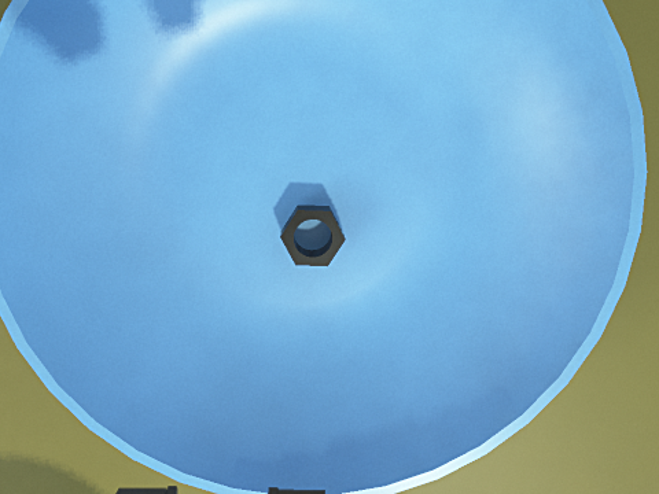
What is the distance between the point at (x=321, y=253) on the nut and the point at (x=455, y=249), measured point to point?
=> Around 4cm.
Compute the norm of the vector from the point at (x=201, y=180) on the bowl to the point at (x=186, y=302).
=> Around 3.7cm.
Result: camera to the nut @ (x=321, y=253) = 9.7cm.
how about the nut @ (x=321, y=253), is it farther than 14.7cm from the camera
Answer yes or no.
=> No.
